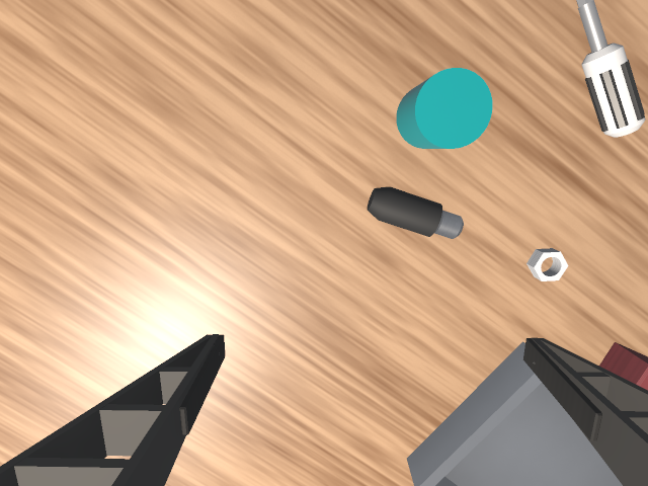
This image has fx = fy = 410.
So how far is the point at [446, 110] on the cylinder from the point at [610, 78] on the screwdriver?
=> 8.9 centimeters
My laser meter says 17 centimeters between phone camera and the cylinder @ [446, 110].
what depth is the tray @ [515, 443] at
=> 25.3 centimeters
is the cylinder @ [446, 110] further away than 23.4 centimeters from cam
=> No
